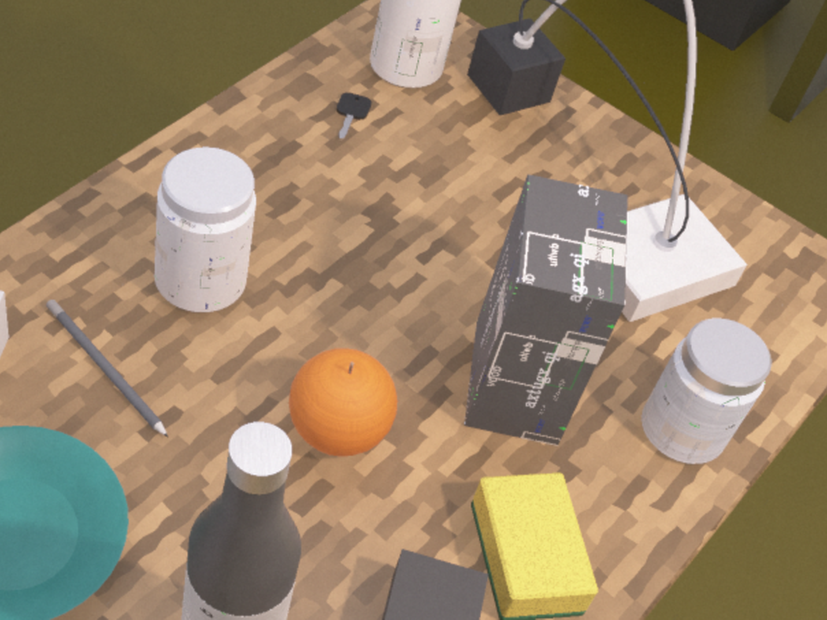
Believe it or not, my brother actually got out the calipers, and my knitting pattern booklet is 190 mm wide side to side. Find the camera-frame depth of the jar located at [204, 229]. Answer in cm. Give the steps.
True span ≈ 6.6 cm
Edges: (157, 226), (251, 232)
Span in pixels = √((251 − 157)² + (232 − 226)²) = 94 px
Focal length ≈ 1310 px
Distance = focal length × true span ÷ span in pixels = 1310 × 6.6 ÷ 94 = 92.0 cm
